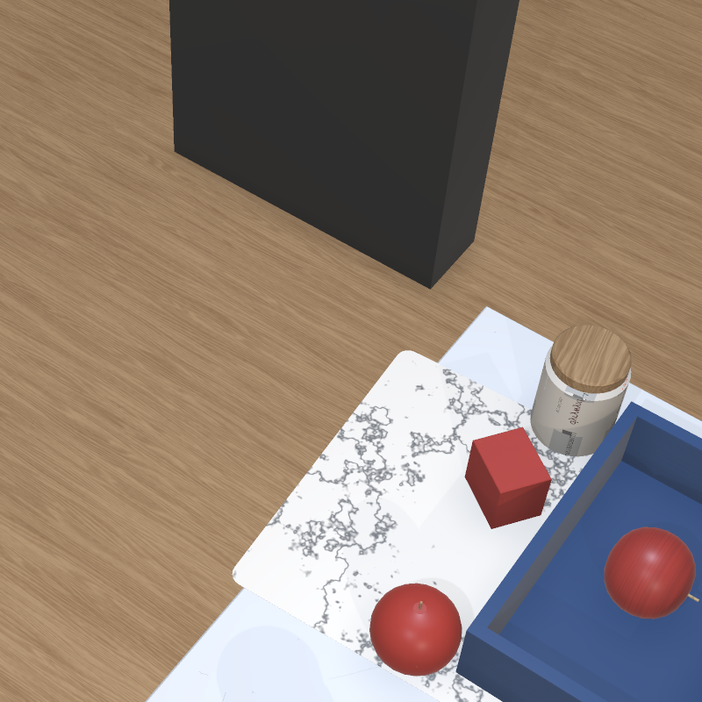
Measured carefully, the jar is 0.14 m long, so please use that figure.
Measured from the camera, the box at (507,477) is 1.48 m away.
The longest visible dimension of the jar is 0.14 m.
